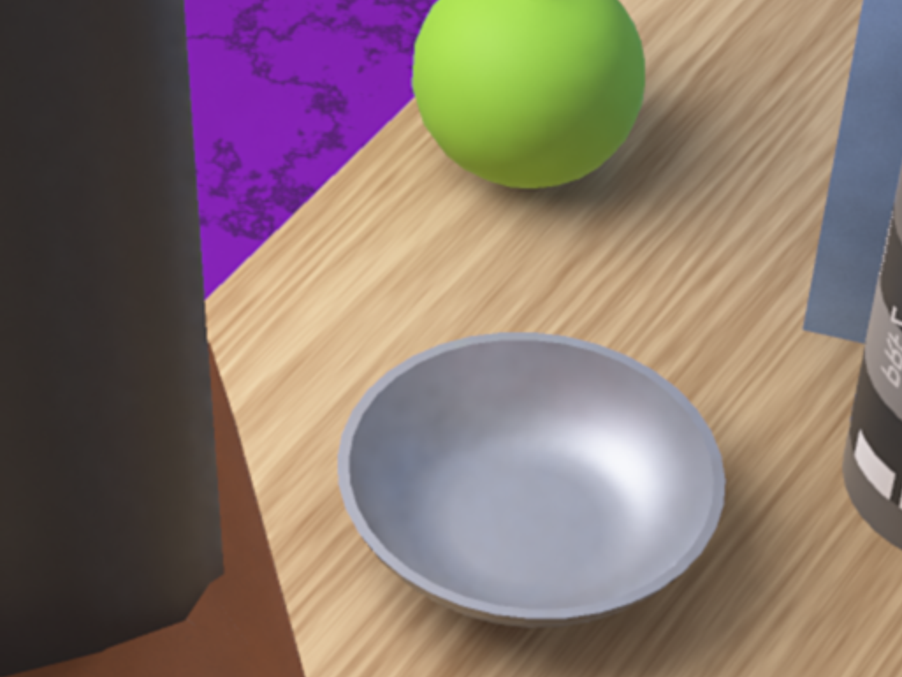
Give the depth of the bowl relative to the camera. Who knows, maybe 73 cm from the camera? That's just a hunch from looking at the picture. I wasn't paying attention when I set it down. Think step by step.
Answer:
Physical size: about 10.1 cm
Edges: (338, 480), (723, 480)
Apparent size = 723 - 338 = 385 px
Focal length: about 3530 px
Depth = focal length * physical size / apparent size = 3530 * 10.1 / 385 = 92.6 cm
